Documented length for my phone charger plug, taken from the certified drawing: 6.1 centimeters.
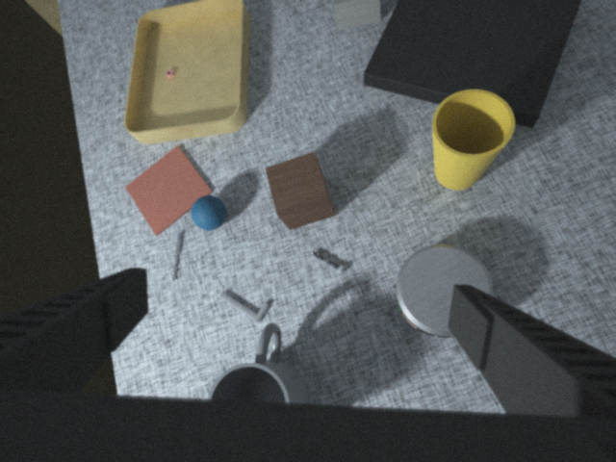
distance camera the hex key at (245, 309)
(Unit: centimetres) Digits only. 42.9
